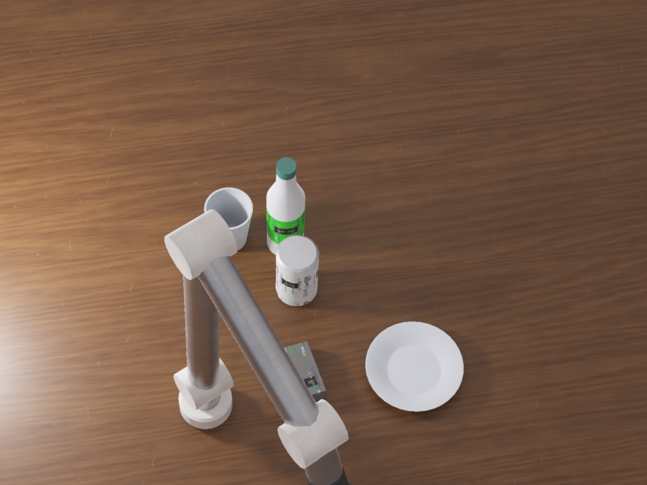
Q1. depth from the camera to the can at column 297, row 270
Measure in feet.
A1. 7.6 ft

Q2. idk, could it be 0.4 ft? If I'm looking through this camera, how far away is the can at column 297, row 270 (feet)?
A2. 7.6 ft

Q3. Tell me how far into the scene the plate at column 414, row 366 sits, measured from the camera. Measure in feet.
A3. 7.8 ft

